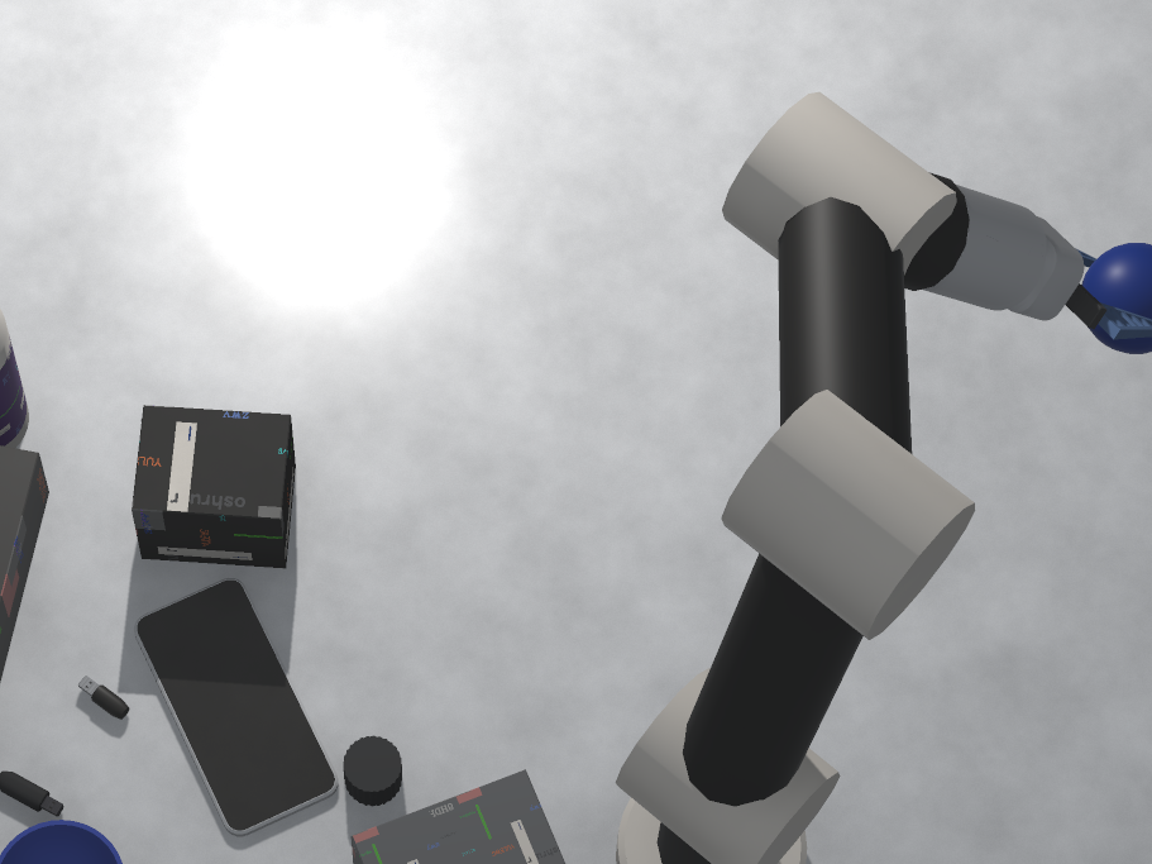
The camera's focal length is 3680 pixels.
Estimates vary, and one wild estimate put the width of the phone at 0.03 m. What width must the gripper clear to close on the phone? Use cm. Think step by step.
Distance ≈ 231.0 cm
Endpoints: (181, 732), (290, 680)
Size in pixels = √((290 - 181)² + (732 - 680)²) = 121 px
Real size = distance × size in pixels / focal length = 231.0 × 121 / 3680 = 7.6 cm
